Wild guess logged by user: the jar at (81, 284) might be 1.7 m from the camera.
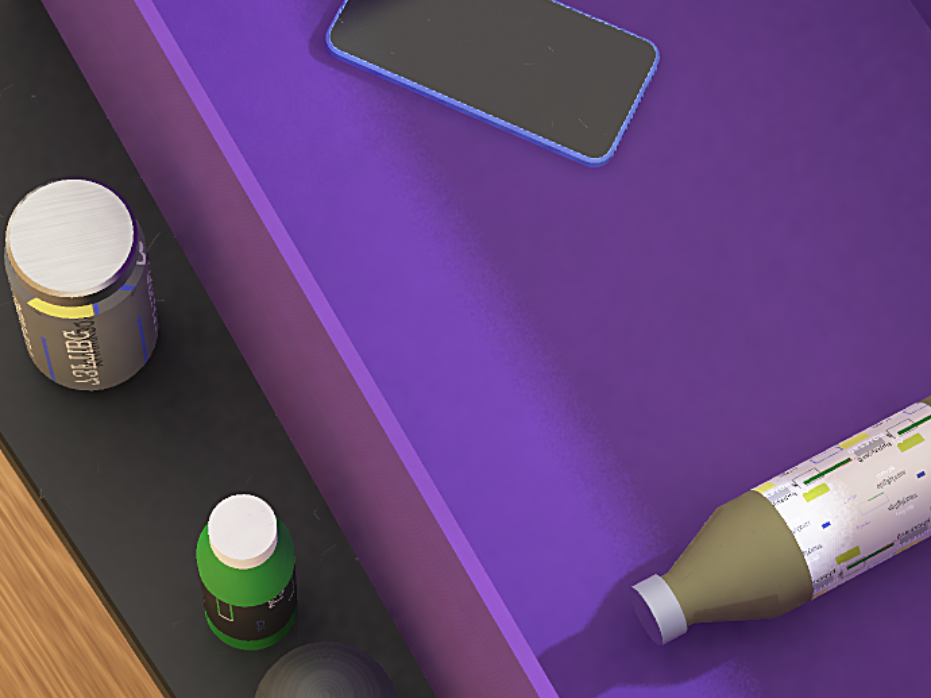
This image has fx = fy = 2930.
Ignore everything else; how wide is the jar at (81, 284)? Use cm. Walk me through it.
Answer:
Distance from the camera ≈ 133.9 cm
Opposite edges: (13, 295), (148, 272)
Size in the image = √((148 − 13)² + (295 − 272)²) = 137 px
Real size = distance from the camera × size in the image ÷ focal length = 133.9 × 137 ÷ 2930 = 6.3 cm
